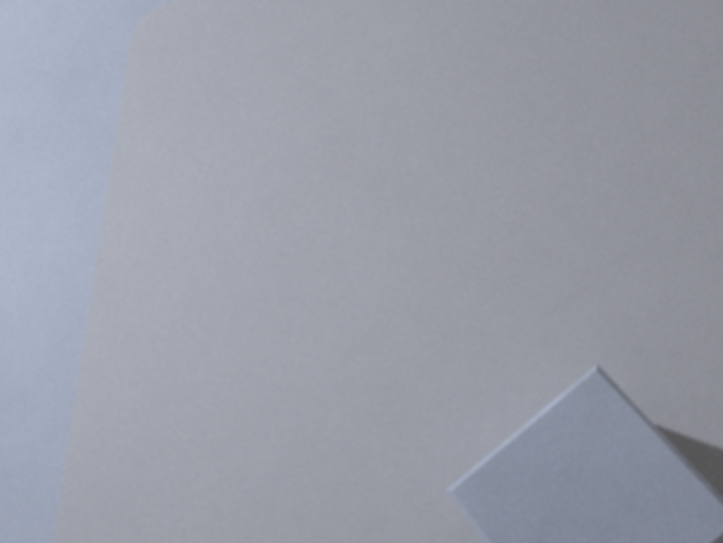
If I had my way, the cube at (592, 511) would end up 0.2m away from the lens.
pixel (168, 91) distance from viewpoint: 0.319m.
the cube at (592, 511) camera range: 0.169m.
